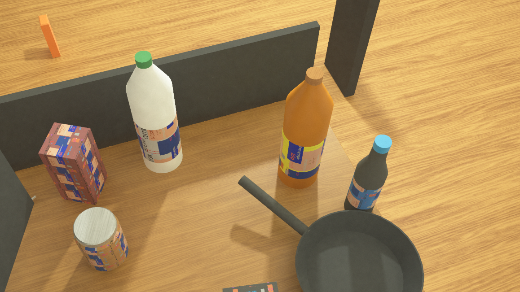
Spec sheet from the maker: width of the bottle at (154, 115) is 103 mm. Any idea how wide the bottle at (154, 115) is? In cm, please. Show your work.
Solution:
Real span = 10.3 cm (from the question)
No estimate is needed, so the answer is 10.3 cm.
